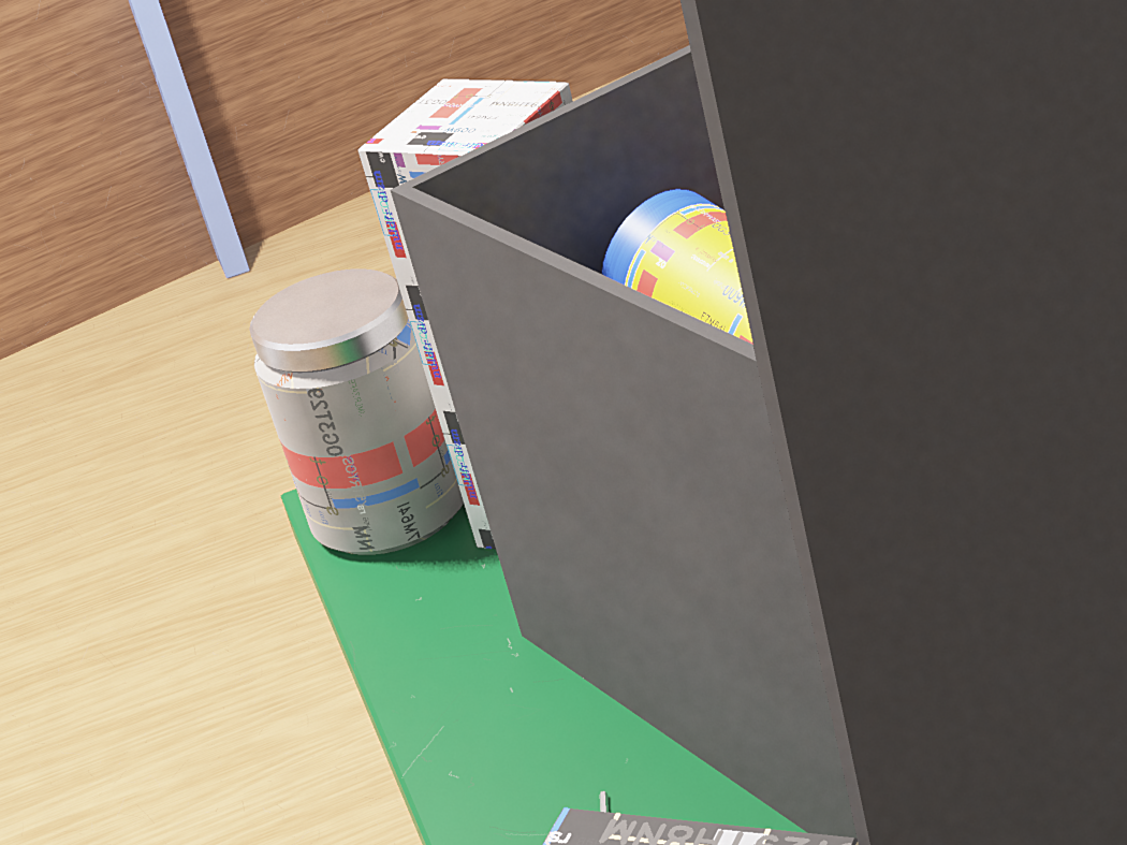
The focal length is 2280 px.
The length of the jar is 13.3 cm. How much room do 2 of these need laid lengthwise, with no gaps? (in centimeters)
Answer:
26.6
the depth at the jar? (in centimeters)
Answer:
102.8
